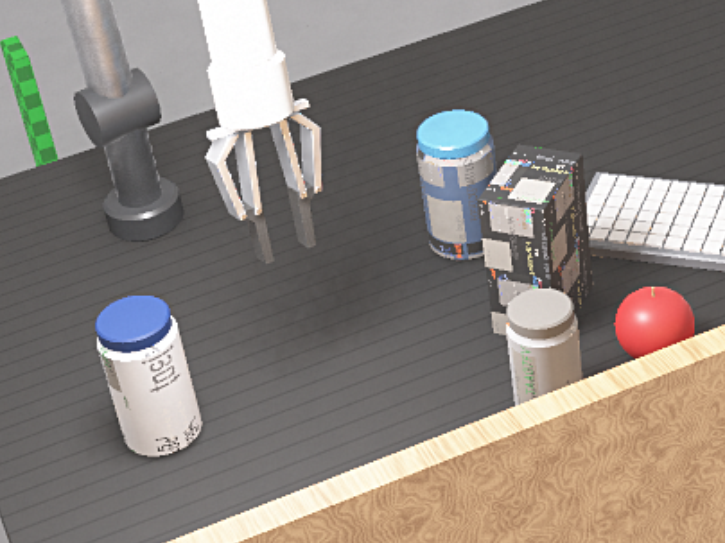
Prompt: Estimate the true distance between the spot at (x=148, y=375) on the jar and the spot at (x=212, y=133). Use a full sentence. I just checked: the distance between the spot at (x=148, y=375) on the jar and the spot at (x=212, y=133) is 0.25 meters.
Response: Measured point to point, the spot at (x=148, y=375) on the jar and the spot at (x=212, y=133) are 0.25 meters apart.

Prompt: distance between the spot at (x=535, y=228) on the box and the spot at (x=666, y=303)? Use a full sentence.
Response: The straight-line distance between the spot at (x=535, y=228) on the box and the spot at (x=666, y=303) is 0.15 meters.

